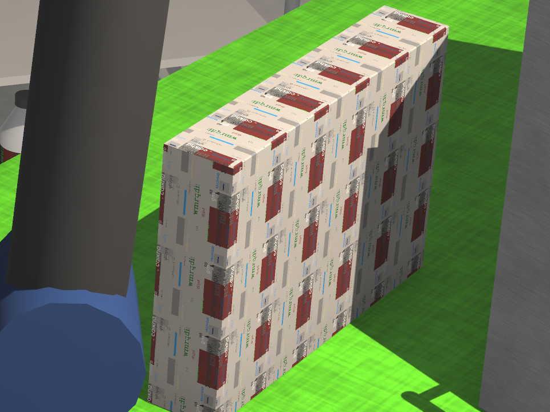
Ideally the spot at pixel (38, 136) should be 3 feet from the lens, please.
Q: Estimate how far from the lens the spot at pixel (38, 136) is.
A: 5.4 feet
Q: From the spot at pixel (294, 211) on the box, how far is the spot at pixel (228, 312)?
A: 0.3 feet
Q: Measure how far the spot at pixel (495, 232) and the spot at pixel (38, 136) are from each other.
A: 2.1 feet
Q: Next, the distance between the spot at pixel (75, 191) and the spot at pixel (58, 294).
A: 0.2 feet
